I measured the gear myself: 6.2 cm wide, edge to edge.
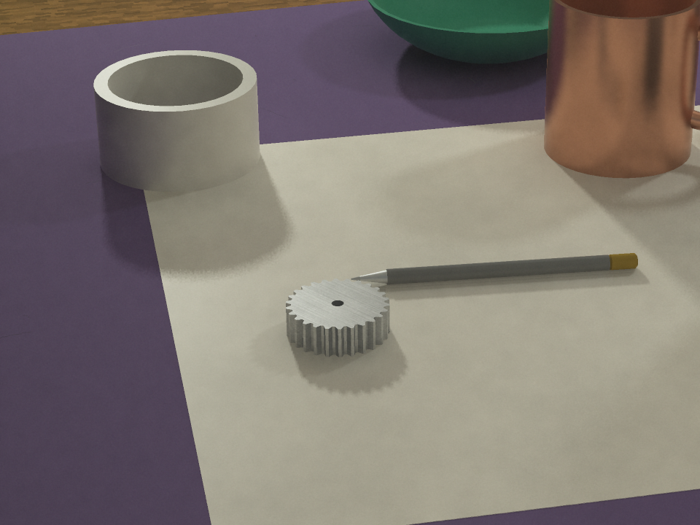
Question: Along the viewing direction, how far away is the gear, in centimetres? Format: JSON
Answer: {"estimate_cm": 109.3}

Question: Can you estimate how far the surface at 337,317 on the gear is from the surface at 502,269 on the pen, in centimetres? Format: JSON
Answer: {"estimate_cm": 13.3}

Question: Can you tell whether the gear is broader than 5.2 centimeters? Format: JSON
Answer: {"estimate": true}

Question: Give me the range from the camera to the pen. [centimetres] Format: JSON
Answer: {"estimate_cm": 117}

